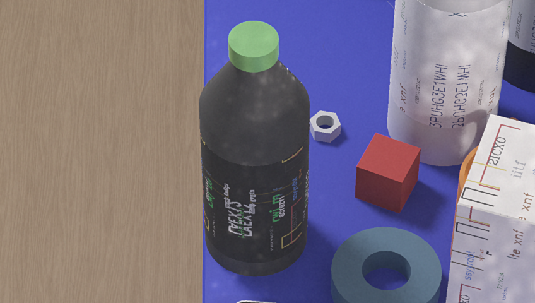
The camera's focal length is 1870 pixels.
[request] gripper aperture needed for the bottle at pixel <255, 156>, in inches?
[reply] 2.6 inches
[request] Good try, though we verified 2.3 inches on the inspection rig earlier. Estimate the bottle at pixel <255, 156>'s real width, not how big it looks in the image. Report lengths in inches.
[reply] 2.3 inches
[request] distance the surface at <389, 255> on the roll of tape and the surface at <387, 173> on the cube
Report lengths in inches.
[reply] 2 inches
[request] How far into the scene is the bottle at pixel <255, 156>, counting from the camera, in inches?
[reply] 38.9 inches
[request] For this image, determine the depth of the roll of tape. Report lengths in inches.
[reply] 41.8 inches
